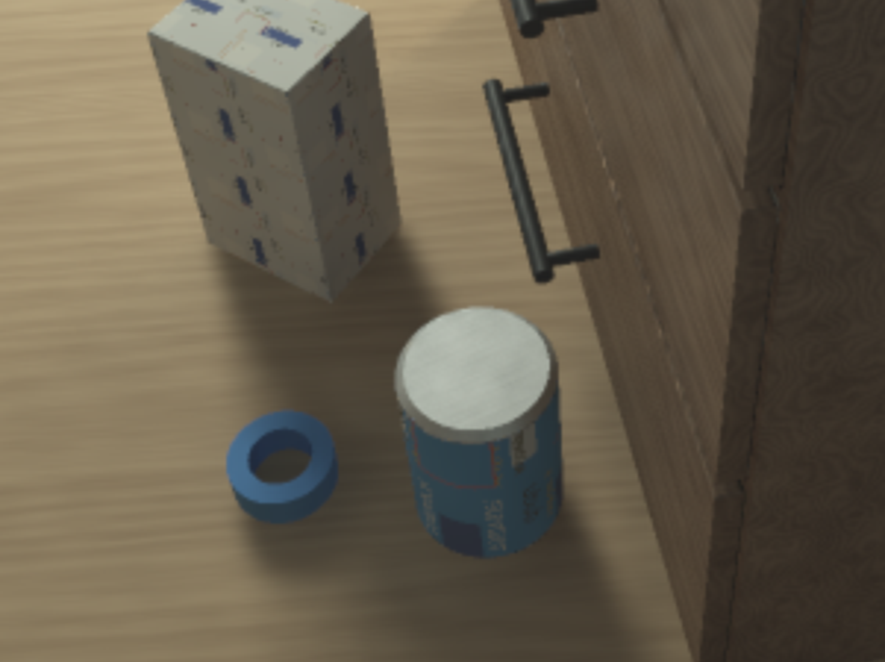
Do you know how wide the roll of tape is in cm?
Somewhere near 5.4 centimeters.

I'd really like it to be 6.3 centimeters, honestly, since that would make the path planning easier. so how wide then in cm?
Somewhere near 5.4 centimeters.

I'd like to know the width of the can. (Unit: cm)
7 centimeters wide.

